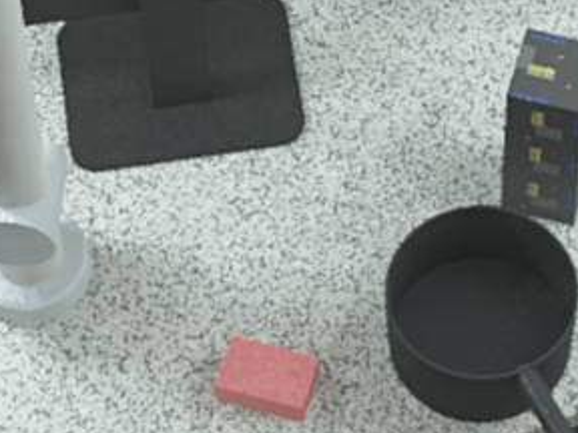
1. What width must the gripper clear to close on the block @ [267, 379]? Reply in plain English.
0.06 m or so.
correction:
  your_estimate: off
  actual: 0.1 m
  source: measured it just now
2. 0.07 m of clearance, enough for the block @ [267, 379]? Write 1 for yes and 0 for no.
0
